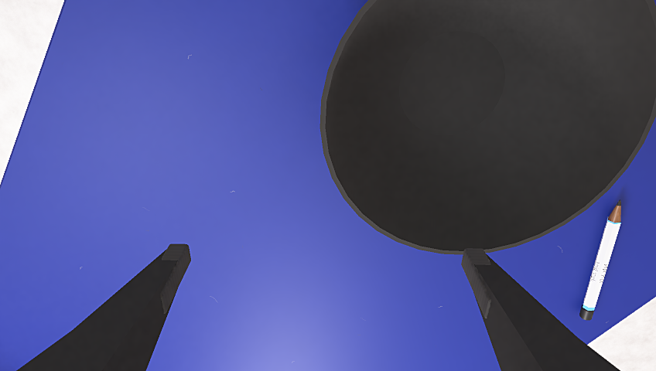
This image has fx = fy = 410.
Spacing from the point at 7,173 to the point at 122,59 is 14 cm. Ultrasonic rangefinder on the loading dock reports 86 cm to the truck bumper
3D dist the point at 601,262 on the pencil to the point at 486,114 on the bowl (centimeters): 17.8
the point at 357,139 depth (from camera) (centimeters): 27.3
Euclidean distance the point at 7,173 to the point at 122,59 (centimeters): 14
